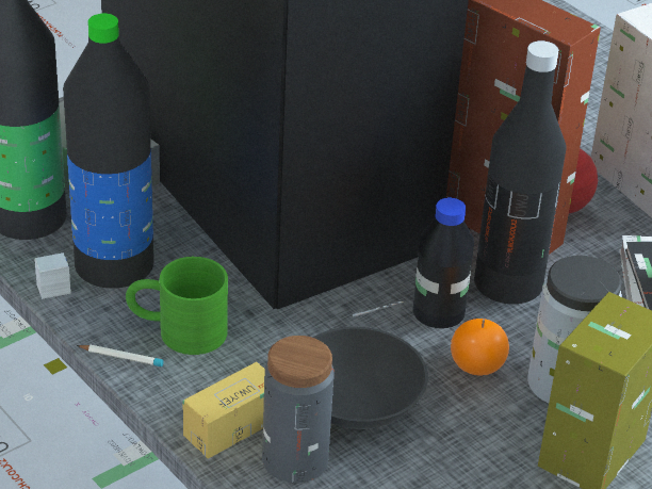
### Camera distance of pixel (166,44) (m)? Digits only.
1.89

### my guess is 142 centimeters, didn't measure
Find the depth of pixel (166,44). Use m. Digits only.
1.89

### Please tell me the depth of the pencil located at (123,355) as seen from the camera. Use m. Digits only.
1.79

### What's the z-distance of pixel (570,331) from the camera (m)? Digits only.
1.69

